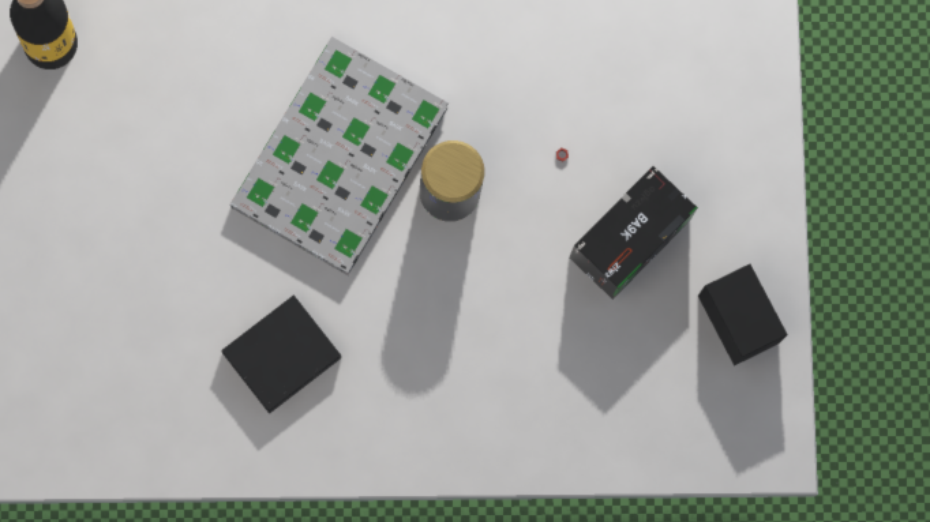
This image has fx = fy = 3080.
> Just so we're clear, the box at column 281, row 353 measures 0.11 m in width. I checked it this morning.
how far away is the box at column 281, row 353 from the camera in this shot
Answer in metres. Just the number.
3.65
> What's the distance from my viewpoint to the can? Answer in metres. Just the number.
3.57
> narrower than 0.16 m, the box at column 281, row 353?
Yes
